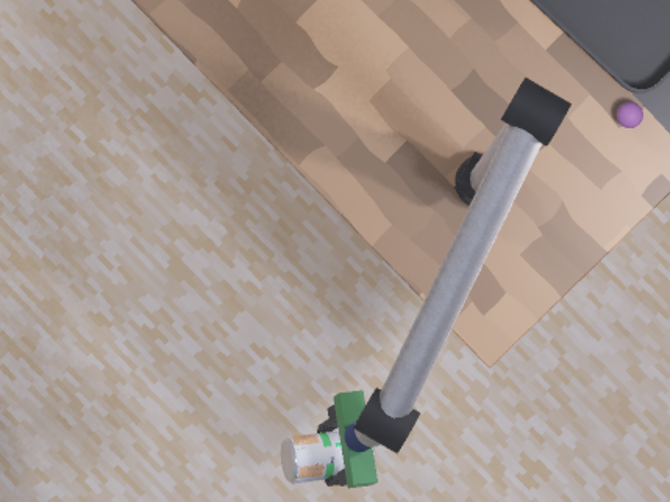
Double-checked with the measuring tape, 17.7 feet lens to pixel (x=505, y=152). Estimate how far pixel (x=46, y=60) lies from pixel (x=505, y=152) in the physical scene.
6.6 feet

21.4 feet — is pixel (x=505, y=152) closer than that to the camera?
yes

